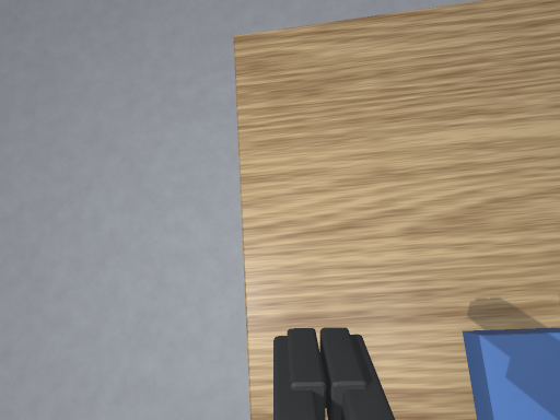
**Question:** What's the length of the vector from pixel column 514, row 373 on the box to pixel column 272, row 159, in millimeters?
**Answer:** Roughly 287 mm

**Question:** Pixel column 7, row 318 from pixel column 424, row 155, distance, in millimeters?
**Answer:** Roughly 1511 mm

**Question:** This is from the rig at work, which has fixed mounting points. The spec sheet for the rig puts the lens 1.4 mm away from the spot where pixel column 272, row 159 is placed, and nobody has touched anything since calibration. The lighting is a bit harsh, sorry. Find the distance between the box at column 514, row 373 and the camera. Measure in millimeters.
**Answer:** Roughly 274 mm

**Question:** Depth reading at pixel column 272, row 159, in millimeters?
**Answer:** About 379 mm, going by the photo. Is 1.4 mm a typo?

